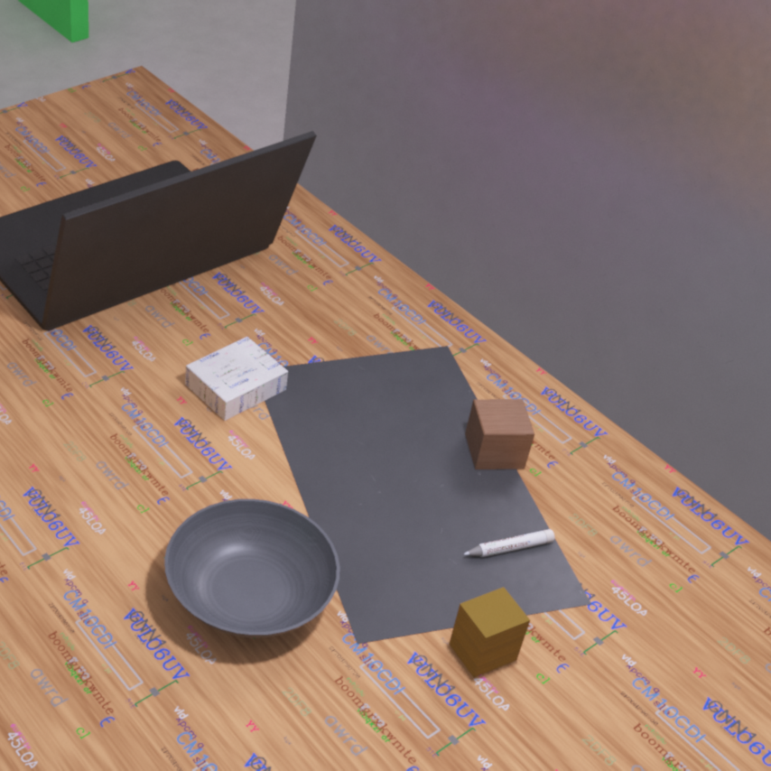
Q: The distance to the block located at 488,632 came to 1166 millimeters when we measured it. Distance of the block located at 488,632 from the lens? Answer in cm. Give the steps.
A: Distance from the camera = 116.6 cm (given)
Answer: 116.6 cm
